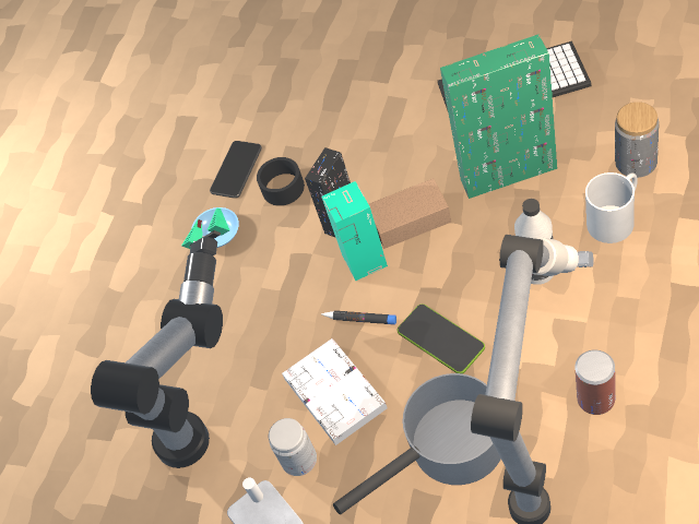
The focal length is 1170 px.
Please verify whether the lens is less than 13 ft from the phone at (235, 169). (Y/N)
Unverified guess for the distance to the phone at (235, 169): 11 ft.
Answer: Y.
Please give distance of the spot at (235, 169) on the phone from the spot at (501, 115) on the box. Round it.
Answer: Around 2 ft.
